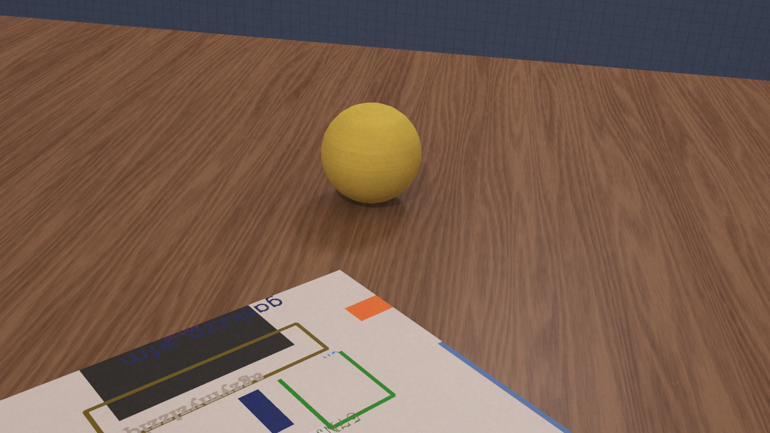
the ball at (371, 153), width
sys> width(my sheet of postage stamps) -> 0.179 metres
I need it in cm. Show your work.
Depth ≈ 34.4 cm
Opposite edges: (335, 117), (406, 188)
Size in pixels = sqrt((406 - 335)^2 + (188 - 117)^2) = 100 px
Focal length ≈ 830 px
Real size = depth * size in pixels / focal length = 34.4 * 100 / 830 = 4.1 cm
